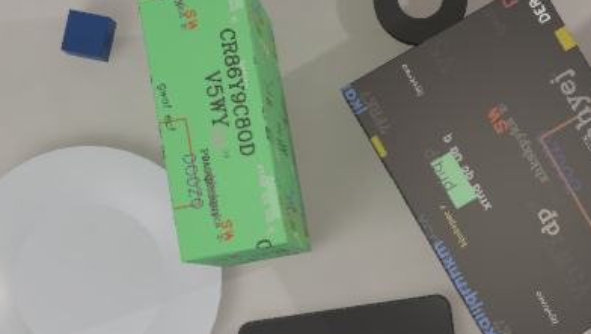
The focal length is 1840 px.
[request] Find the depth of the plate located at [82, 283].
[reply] ~1.31 meters
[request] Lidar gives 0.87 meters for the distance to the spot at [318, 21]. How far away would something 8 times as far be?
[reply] 6.96 meters
